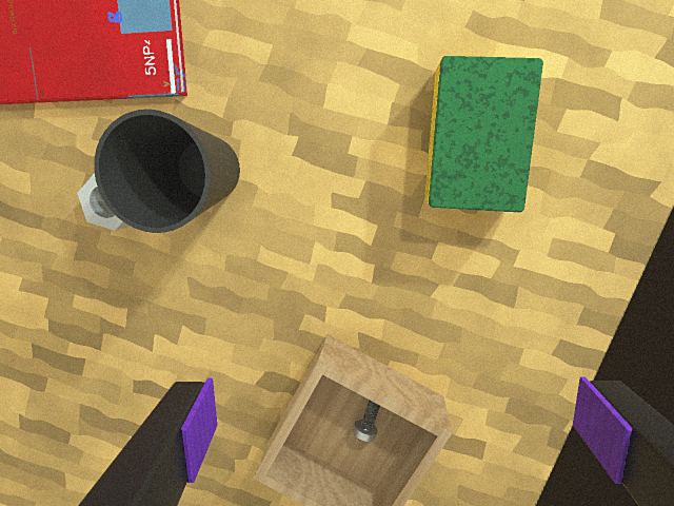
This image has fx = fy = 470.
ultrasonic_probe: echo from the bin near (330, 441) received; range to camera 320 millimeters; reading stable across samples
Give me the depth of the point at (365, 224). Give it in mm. 290 millimeters
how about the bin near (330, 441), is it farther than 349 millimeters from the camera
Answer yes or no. No
